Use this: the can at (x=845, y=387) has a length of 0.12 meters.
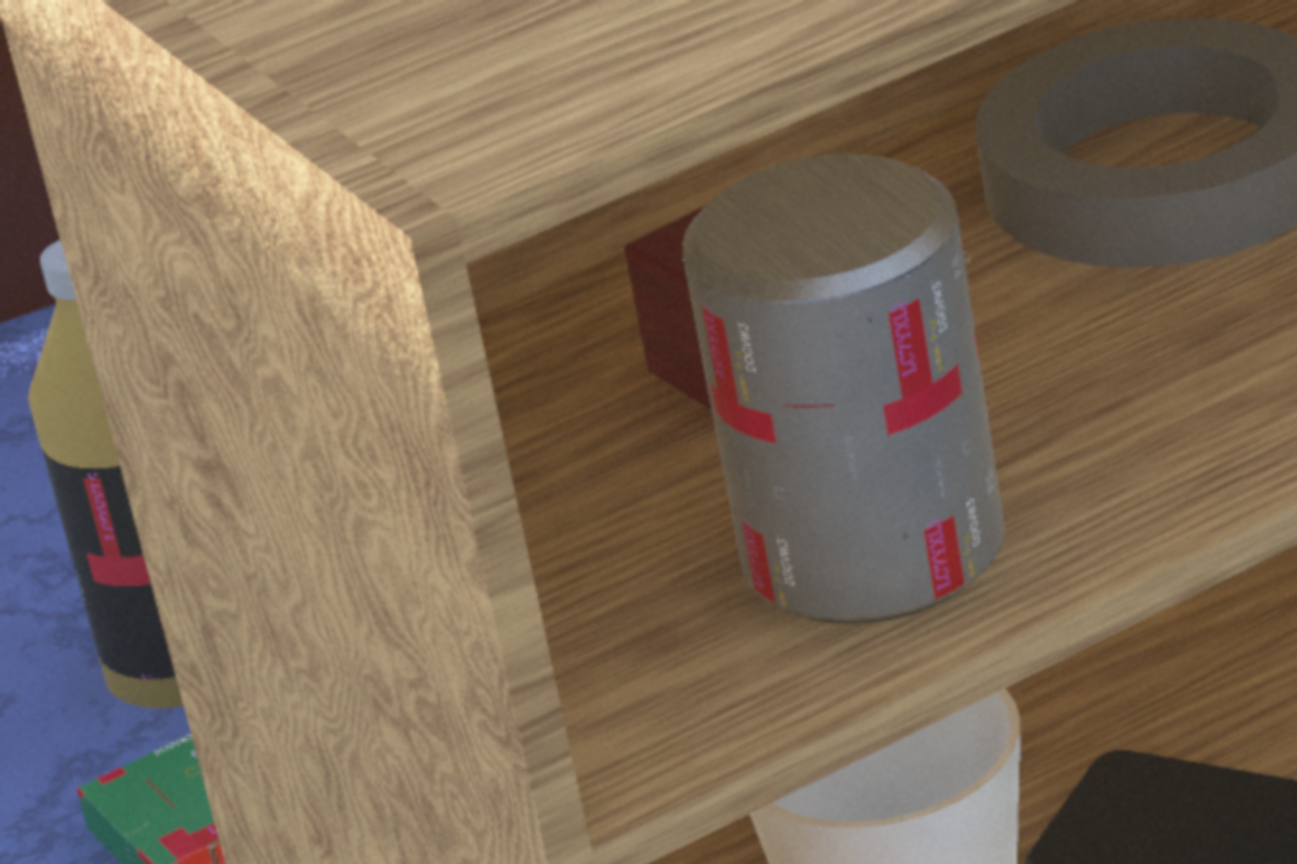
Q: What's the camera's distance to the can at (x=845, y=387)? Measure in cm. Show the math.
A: Real span ≈ 12.0 cm (from the question)
Edges: (808, 157), (879, 621)
Span in pixels = √((879 − 808)² + (621 − 157)²) = 469 px
Focal length ≈ 4950 px
Distance = focal length × real span ÷ span in pixels = 4950 × 12.0 ÷ 469 = 126.7 cm
